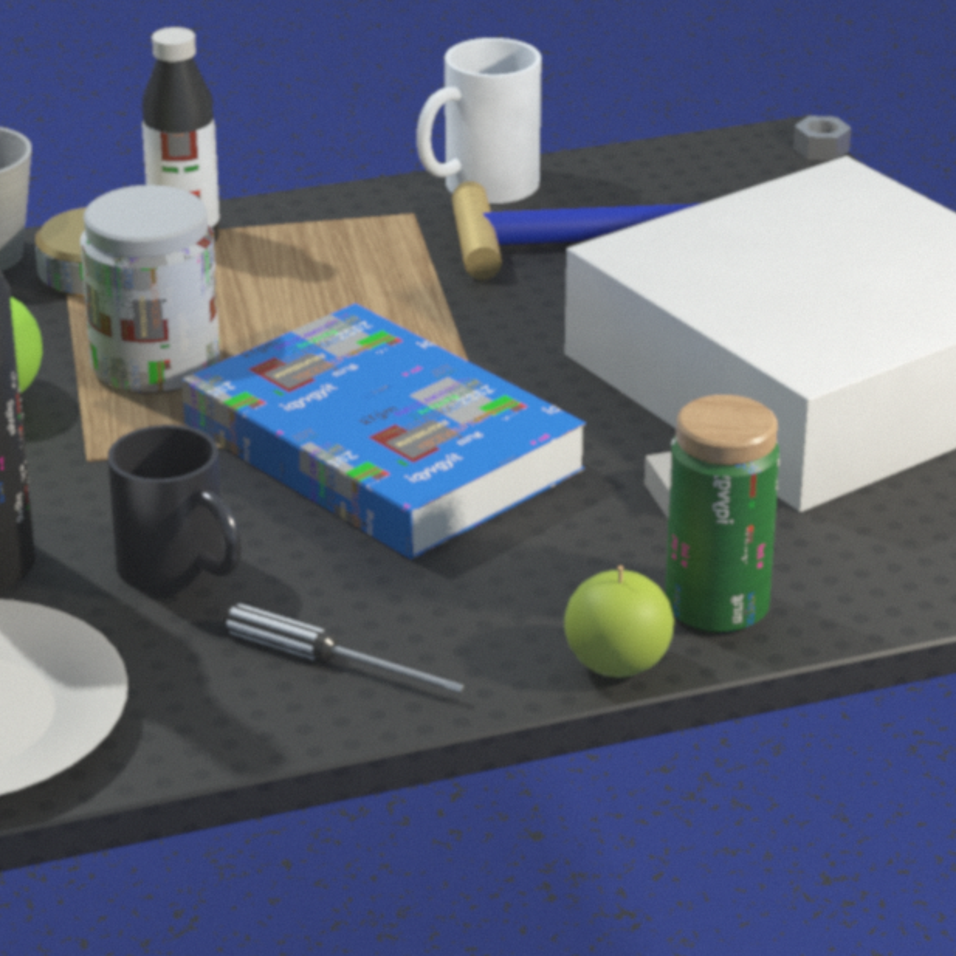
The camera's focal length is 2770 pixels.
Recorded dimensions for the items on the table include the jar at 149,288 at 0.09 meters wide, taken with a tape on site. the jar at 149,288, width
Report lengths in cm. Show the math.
Real size = 9.0 cm, as given
Answer: 9.0 cm
